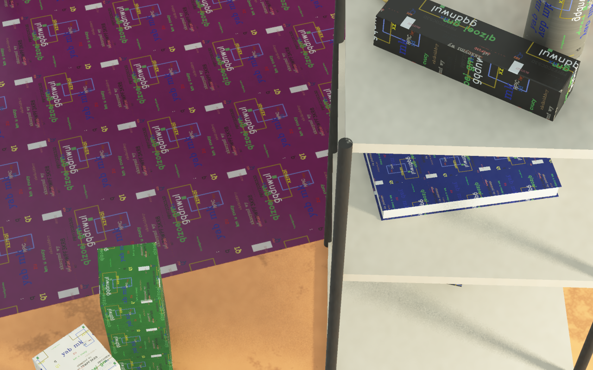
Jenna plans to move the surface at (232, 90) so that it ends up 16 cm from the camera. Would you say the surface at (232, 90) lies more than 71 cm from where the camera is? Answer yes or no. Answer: yes
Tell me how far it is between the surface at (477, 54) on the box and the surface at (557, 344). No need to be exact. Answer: Straight-line distance, the surface at (477, 54) on the box to the surface at (557, 344): 45 cm.
